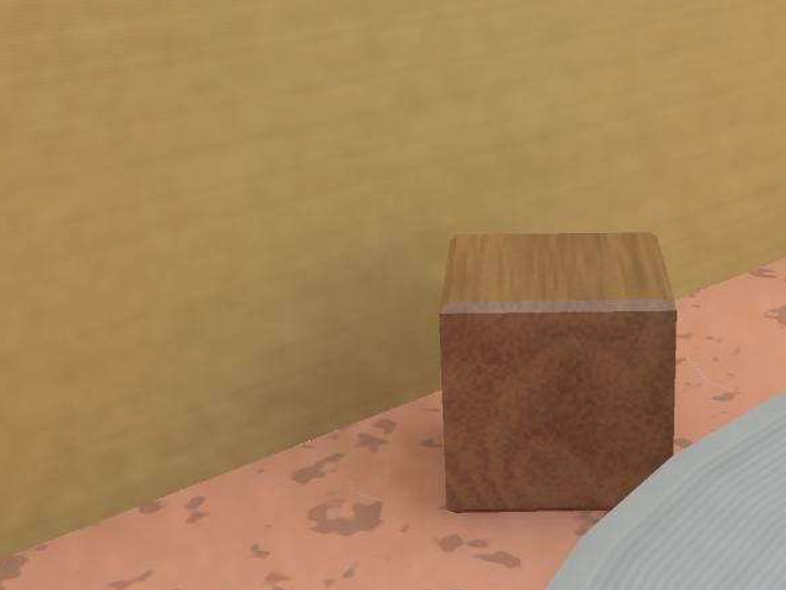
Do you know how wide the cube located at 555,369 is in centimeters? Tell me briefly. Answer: Measured across, the cube located at 555,369 comes to 3cm.
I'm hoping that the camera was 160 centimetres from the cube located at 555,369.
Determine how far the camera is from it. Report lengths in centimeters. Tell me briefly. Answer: The scene depth at the cube located at 555,369 is 18.9cm.
